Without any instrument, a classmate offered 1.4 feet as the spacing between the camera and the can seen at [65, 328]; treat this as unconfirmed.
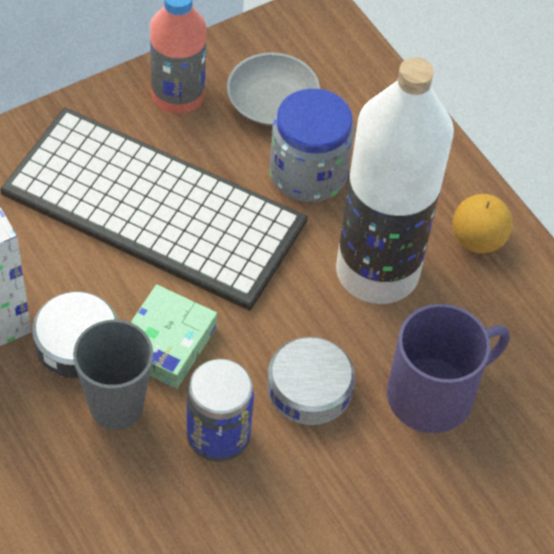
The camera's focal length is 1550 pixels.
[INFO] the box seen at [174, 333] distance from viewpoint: 5 feet
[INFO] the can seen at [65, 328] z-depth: 5 feet
